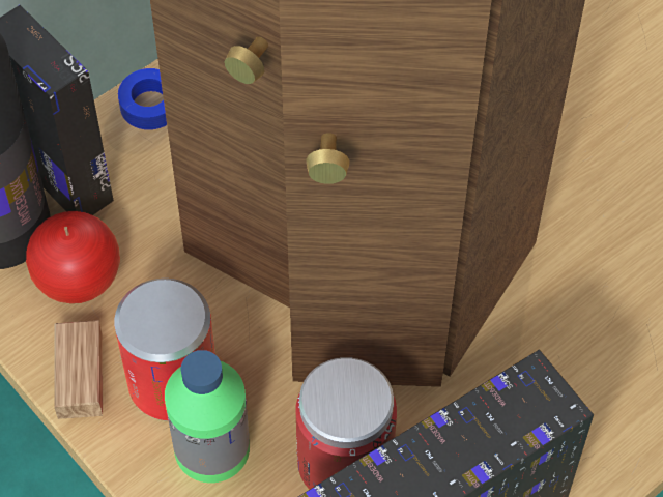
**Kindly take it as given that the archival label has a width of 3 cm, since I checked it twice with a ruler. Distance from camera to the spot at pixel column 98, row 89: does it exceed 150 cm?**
yes

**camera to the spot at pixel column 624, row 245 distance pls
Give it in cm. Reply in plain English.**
Along the camera's viewing axis, the spot at pixel column 624, row 245 is 143 cm out.

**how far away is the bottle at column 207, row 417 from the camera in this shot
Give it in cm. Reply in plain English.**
Relative to the camera, the bottle at column 207, row 417 sits at a depth of 123 cm.

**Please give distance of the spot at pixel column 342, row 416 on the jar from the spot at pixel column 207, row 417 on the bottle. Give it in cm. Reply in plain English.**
In the real scene, the spot at pixel column 342, row 416 on the jar and the spot at pixel column 207, row 417 on the bottle are separated by 10 cm, point to point.

